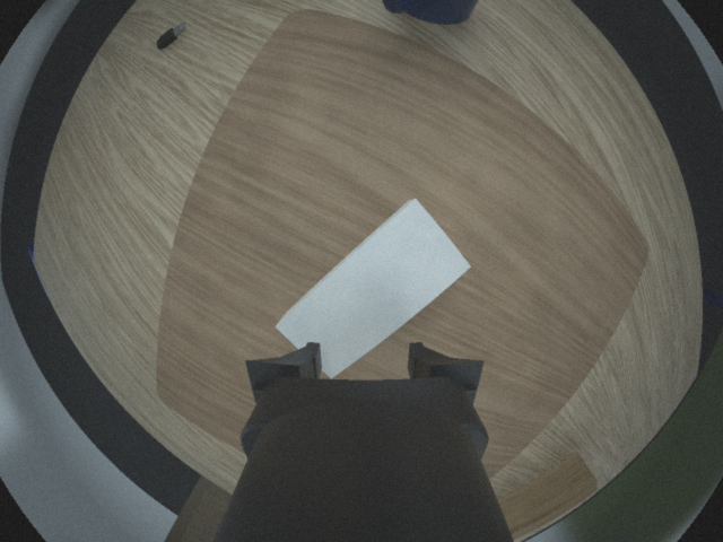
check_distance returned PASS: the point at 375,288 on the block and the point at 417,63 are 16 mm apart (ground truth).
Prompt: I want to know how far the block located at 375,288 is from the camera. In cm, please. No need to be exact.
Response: roughly 14 cm

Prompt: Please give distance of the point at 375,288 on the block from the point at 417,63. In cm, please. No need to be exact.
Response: About 16 cm, going by the photo. Is 16 mm a typo?

